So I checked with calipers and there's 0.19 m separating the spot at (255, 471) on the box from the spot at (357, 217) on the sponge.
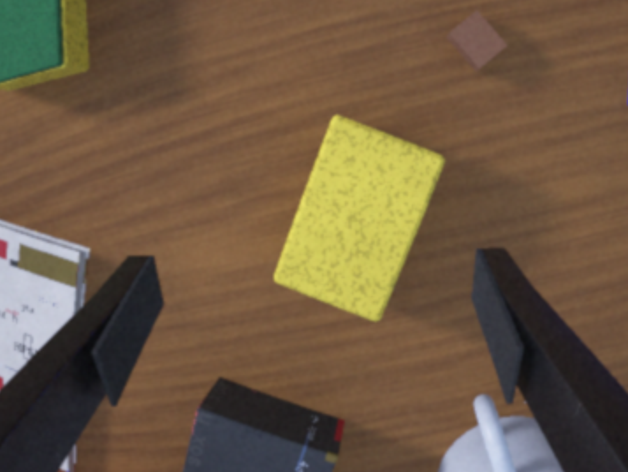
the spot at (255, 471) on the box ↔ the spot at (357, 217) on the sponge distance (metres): 0.19
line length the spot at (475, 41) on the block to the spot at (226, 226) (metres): 0.213
